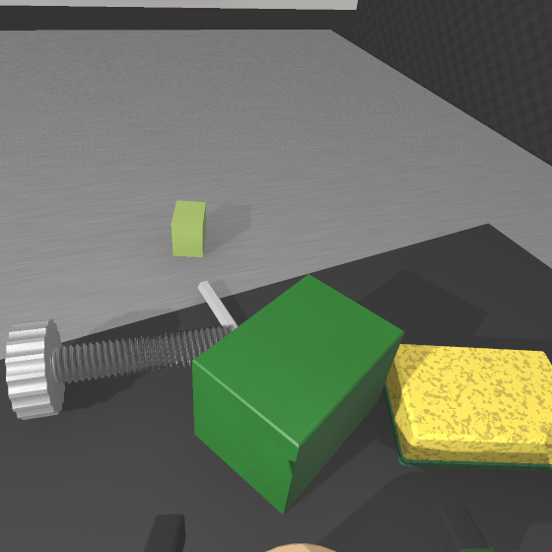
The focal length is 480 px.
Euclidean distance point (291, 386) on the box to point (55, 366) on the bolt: 11.9 cm.
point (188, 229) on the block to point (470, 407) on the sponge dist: 21.3 cm.
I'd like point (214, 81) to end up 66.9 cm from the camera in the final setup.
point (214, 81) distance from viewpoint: 64.1 cm.
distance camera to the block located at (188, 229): 33.9 cm.
